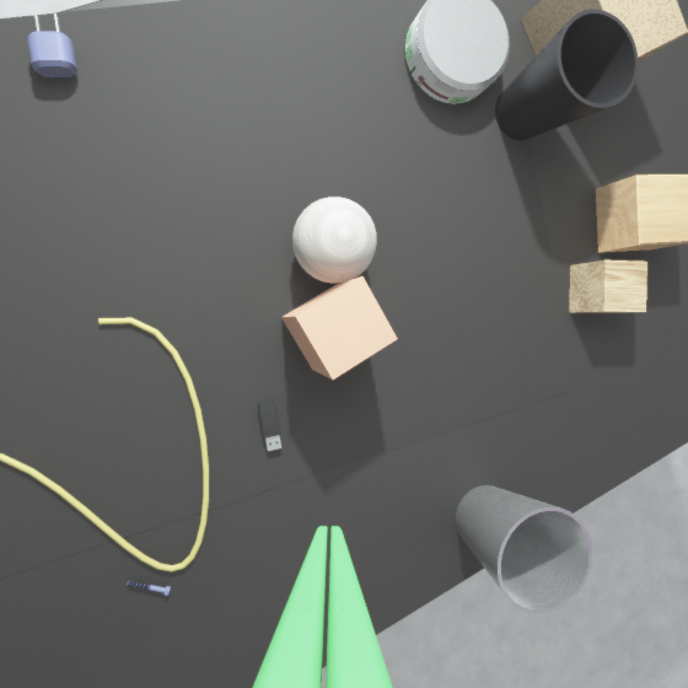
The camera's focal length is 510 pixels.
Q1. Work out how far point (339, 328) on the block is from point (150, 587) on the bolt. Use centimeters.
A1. approx. 26.1 centimeters

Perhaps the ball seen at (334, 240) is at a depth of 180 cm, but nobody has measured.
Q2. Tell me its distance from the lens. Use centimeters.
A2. approx. 36.9 centimeters

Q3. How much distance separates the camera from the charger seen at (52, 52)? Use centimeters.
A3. approx. 35.8 centimeters

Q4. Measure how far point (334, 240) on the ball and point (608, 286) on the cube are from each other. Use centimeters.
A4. approx. 25.8 centimeters

